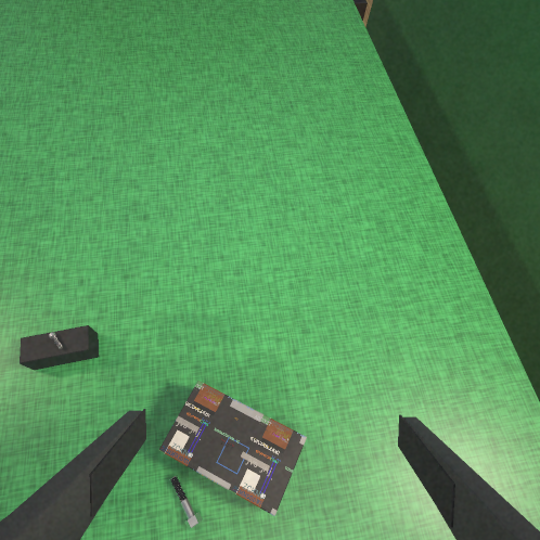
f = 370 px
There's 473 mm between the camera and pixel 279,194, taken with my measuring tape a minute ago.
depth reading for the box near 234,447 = 291 mm.
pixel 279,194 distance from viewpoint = 473 mm.
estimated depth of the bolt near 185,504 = 304 mm.
